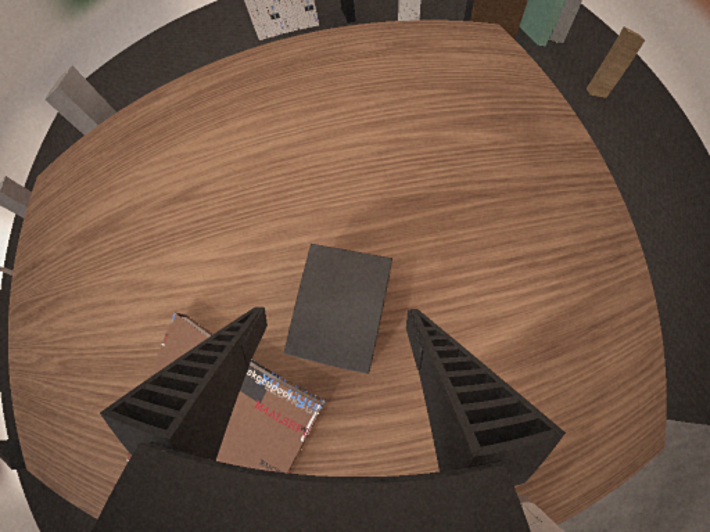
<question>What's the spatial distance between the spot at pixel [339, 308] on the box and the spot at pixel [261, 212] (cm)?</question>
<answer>12.8 cm.</answer>
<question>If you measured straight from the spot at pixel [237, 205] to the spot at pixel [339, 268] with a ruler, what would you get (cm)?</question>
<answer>13.6 cm.</answer>
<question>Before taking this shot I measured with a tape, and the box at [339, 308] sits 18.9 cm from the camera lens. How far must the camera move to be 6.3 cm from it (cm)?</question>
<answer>12.6 cm.</answer>
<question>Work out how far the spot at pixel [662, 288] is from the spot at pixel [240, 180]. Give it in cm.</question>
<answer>231.7 cm.</answer>
